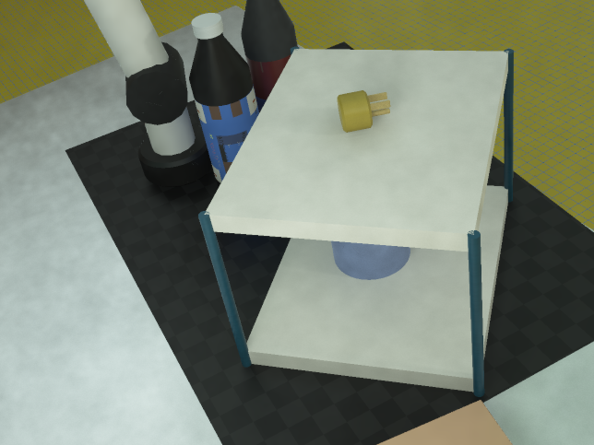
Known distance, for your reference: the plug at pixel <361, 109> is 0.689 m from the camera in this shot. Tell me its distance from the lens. Based on your figure, 0.689 m.
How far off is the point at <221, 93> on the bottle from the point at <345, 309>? I get 0.257 m.
